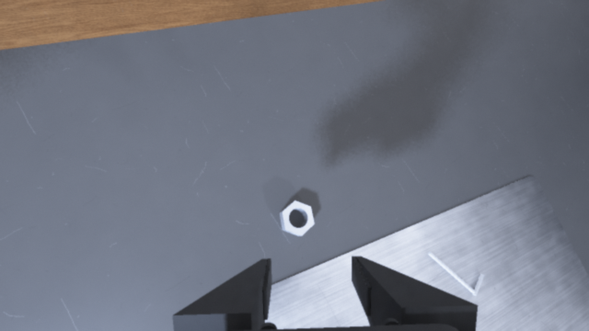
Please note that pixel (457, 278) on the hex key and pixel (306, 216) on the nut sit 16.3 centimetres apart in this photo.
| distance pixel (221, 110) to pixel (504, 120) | 35.4 centimetres |
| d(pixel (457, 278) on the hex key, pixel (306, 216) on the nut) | 16.3 centimetres |
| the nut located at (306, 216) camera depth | 21.4 centimetres |
